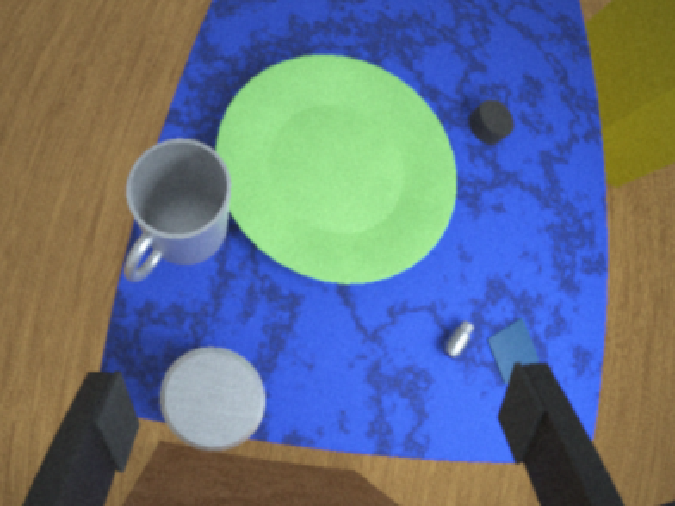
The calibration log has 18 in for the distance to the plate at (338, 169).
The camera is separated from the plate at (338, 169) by 18 in.
